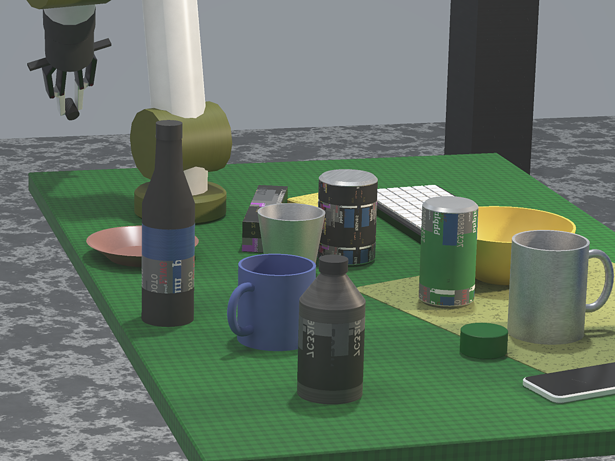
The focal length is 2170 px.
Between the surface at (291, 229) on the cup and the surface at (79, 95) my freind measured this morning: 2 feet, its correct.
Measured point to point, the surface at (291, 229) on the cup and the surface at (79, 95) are 2 feet apart.
